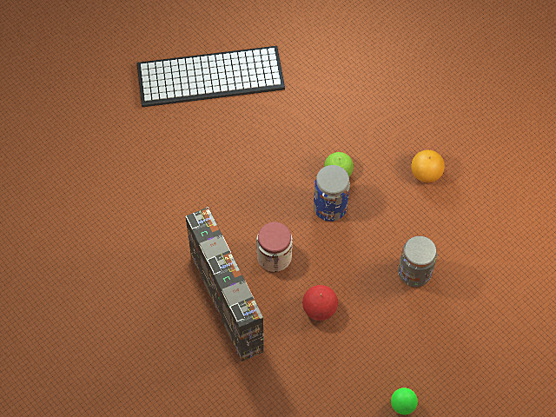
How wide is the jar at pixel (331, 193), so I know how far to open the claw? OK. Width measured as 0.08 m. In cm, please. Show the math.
Real size = 8.0 cm (from the question)
There's nothing to calculate: the width is 8.0 cm.
